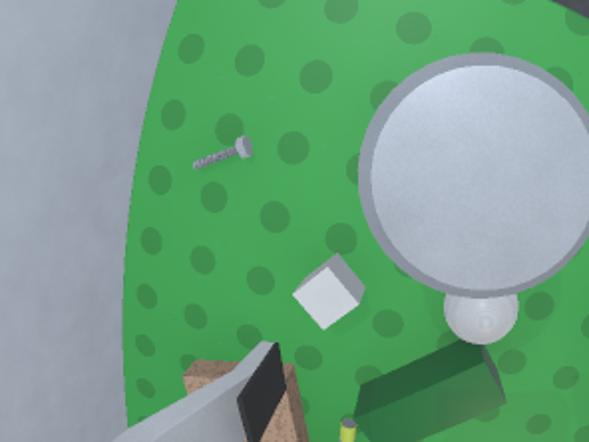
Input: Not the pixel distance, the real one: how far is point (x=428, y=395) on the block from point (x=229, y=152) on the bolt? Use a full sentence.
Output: In the real scene, point (x=428, y=395) on the block and point (x=229, y=152) on the bolt are separated by 17.2cm, point to point.
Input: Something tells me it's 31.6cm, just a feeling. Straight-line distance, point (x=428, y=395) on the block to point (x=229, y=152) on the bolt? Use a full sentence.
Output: In the real scene, point (x=428, y=395) on the block and point (x=229, y=152) on the bolt are separated by 17.2cm, point to point.
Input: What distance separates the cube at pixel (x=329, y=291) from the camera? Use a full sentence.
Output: The distance between the lens and the cube at pixel (x=329, y=291) is 21.8cm.
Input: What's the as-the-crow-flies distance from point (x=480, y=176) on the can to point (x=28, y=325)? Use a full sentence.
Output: Taking depth into account, point (x=480, y=176) on the can and point (x=28, y=325) are 64.4cm apart.
